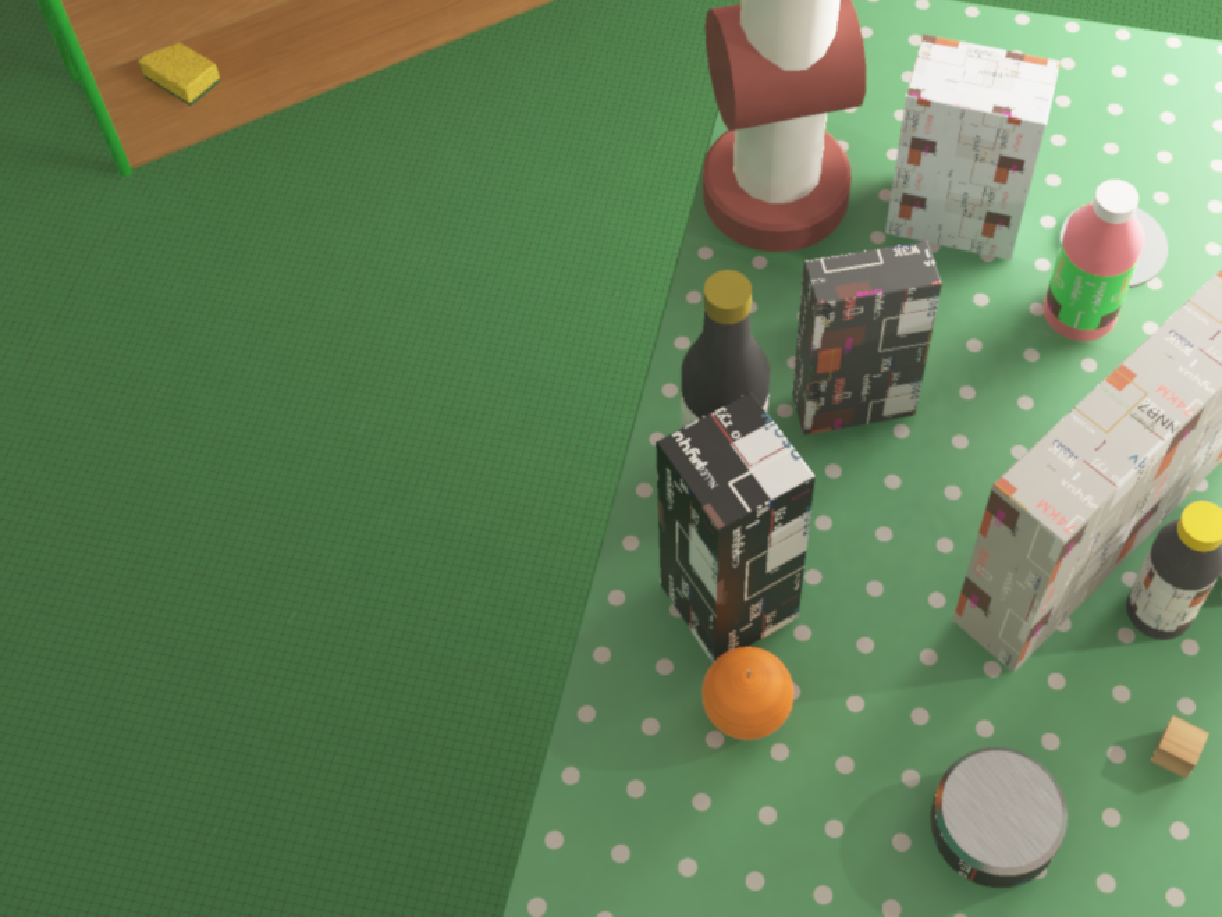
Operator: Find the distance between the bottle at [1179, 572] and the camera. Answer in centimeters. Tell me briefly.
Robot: Somewhere near 113.6 cm.
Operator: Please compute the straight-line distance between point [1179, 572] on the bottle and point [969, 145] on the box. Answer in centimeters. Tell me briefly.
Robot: approx 35.9 cm
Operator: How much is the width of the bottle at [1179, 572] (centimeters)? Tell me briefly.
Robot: roughly 4.4 cm
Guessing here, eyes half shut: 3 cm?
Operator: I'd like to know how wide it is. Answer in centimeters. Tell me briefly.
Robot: 4.4 cm, roughly.
